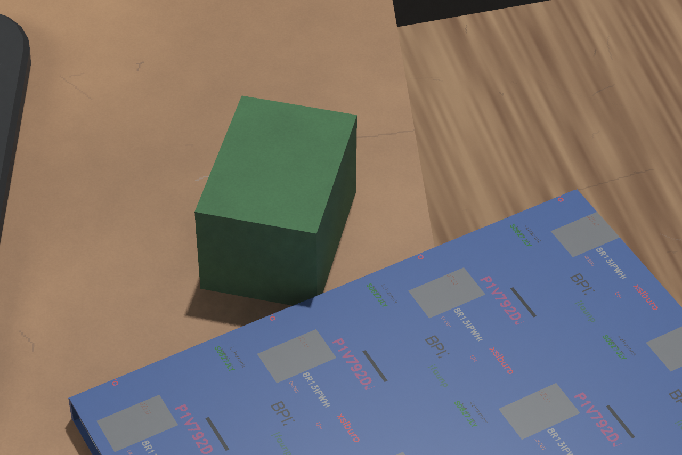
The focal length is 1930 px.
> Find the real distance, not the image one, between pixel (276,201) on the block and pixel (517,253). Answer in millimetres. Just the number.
86
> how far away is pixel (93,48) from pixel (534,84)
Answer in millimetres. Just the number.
172
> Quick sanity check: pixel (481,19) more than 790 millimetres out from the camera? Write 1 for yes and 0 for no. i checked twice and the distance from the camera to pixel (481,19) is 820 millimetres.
1.
